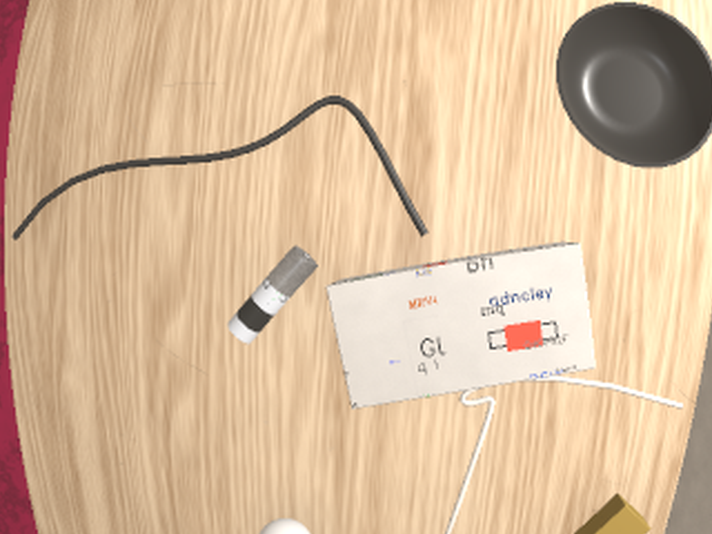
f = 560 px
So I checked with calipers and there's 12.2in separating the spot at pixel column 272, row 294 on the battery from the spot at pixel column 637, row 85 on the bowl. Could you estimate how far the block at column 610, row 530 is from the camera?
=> 14.5in.
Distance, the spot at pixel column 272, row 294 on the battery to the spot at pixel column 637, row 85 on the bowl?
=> 12.2in.
